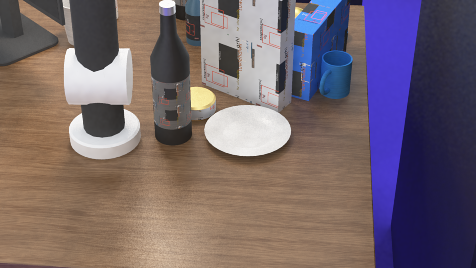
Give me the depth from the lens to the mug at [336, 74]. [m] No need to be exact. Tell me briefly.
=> About 1.9 m from the camera.
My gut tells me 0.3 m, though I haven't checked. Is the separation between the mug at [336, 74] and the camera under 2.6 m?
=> Yes.
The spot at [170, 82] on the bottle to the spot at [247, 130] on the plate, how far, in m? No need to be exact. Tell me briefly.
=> About 0.2 m, straight-line.
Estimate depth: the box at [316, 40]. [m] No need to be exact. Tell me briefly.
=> That's 1.9 m.
